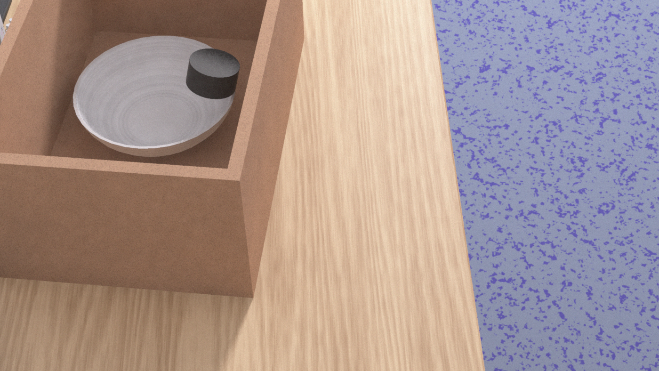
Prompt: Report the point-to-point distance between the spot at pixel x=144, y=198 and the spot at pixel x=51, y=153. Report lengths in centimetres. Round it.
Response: 27cm

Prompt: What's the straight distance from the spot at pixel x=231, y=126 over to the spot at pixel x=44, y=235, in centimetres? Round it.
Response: 27cm

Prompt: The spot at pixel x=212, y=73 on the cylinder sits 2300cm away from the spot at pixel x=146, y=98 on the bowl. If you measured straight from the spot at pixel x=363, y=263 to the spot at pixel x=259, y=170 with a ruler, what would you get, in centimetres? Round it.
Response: 14cm

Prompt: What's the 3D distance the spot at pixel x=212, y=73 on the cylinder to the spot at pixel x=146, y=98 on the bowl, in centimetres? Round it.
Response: That 2300cm doesn't fit this picture. I'd estimate 13cm.

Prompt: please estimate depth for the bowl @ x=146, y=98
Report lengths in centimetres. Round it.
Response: 133cm

